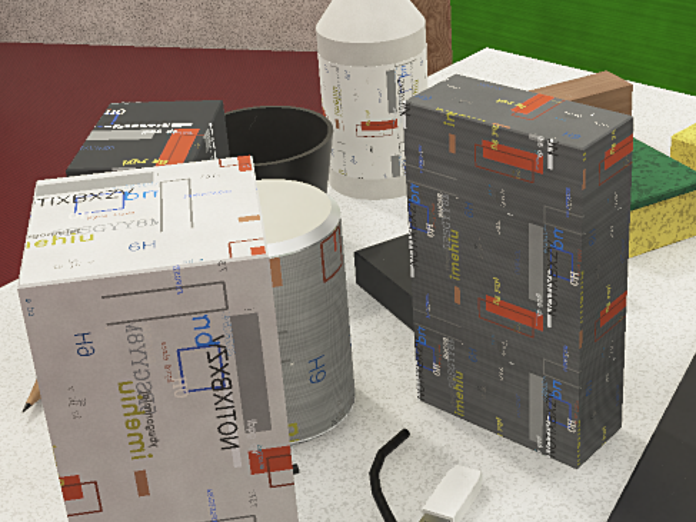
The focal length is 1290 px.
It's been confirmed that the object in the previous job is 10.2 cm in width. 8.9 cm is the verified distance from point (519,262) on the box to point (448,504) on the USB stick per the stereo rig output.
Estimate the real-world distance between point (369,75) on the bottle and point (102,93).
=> 238.6 cm
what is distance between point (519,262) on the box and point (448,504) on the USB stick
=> I get 8.9 cm.
